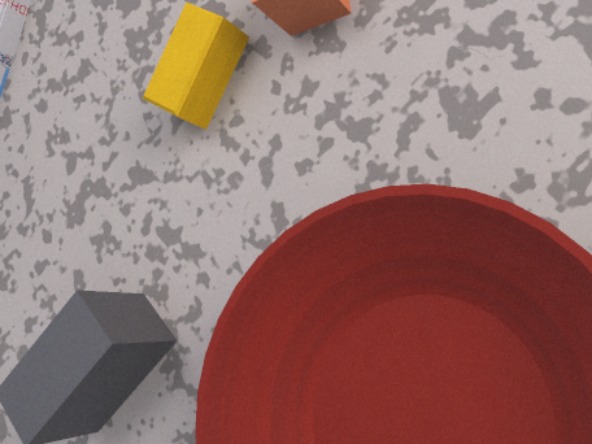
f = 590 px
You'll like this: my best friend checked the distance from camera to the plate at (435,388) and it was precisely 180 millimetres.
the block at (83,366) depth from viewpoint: 218 millimetres
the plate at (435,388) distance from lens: 180 millimetres
